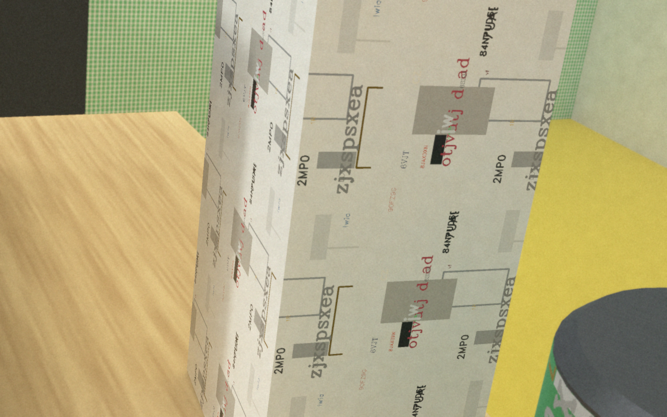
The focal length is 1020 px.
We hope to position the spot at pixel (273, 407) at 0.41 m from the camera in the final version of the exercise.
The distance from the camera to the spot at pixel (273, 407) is 0.28 m.
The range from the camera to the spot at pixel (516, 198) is 0.28 m.
